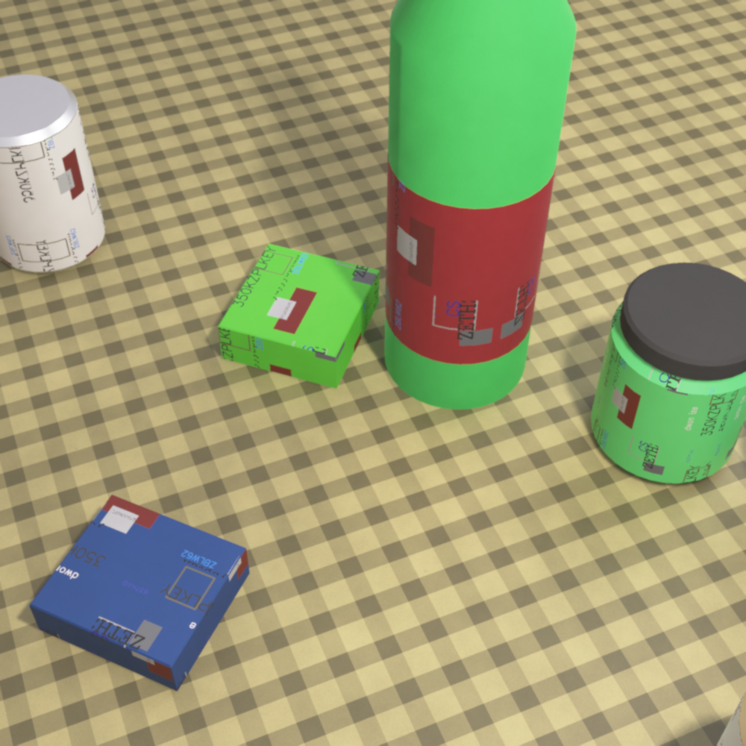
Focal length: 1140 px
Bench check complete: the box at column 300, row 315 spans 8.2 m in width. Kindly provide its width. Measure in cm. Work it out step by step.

8.2 m can't be right, so I'll go by the picture.
Distance ~ 71.0 cm
Edges: (235, 297), (364, 331)
Size in the image = sqrt((364 - 235)**2 + (331 - 297)**2) = 133 px
Actual size = distance * size in the image / focal length = 71.0 * 133 / 1140 = 8.3 cm
